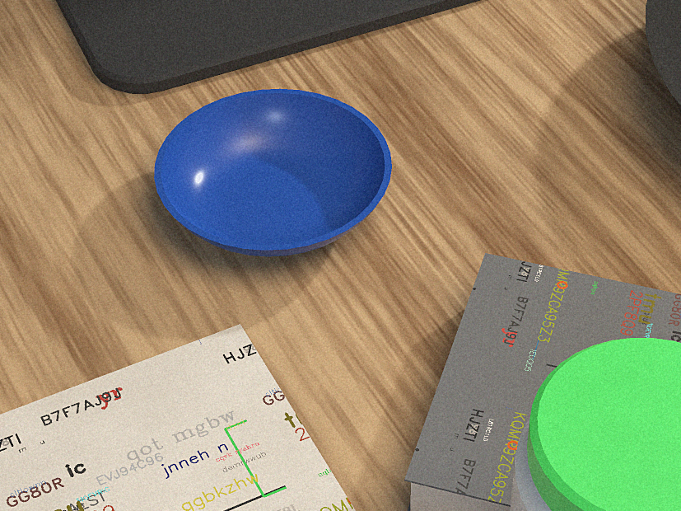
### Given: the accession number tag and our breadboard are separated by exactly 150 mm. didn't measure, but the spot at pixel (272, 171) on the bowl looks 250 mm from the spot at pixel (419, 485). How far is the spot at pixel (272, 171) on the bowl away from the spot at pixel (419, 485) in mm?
195 mm

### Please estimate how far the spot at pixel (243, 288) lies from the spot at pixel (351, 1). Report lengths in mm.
189 mm

